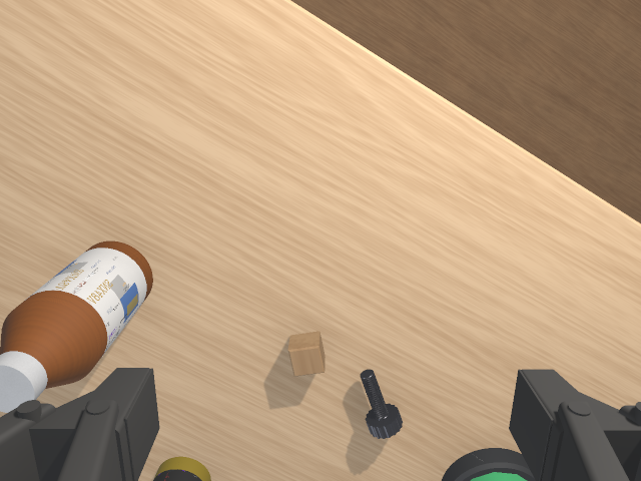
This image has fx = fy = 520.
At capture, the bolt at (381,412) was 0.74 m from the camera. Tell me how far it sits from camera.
0.74 m
